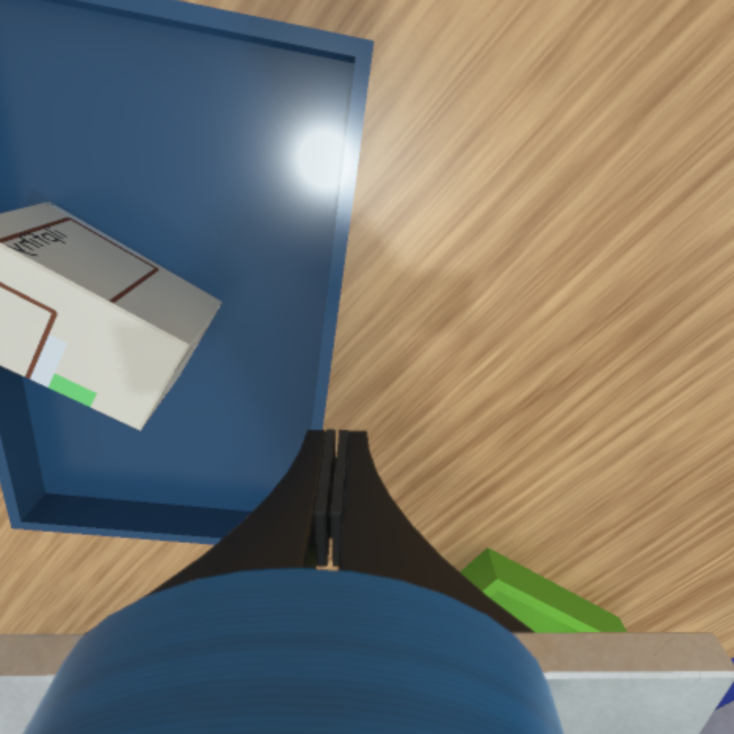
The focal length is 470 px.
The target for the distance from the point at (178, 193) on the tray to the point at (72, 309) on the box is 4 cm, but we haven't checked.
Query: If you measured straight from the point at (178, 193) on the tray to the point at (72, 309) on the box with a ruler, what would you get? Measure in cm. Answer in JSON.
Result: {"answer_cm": 5.2}
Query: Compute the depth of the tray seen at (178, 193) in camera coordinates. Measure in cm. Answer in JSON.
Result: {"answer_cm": 16}
